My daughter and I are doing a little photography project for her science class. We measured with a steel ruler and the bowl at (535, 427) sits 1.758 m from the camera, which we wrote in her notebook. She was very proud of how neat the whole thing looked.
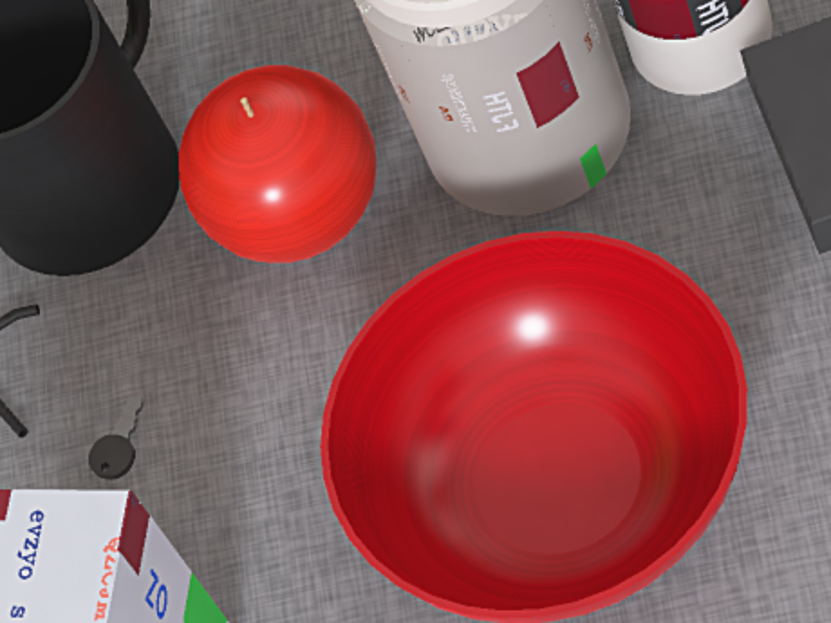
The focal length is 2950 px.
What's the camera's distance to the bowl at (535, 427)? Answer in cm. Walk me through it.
Distance = 175.8 cm (given)
So the depth is 175.8 cm.
